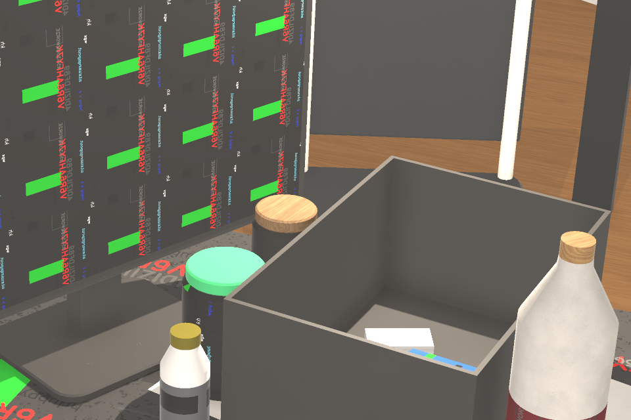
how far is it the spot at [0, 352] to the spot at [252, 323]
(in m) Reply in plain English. Going straight from the spot at [0, 352] to the spot at [252, 323] covers 0.34 metres.
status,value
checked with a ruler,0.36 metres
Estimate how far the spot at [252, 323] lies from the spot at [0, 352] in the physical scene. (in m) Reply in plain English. Between the spot at [0, 352] and the spot at [252, 323], the distance is 0.36 metres.
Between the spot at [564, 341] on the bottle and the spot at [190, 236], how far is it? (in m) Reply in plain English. Going straight from the spot at [564, 341] on the bottle to the spot at [190, 236] covers 0.59 metres.
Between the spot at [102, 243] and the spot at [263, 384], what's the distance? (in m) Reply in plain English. The distance from the spot at [102, 243] to the spot at [263, 384] is 0.29 metres.
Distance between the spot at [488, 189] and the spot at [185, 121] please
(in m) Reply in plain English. A straight line from the spot at [488, 189] to the spot at [185, 121] would be 0.36 metres long.
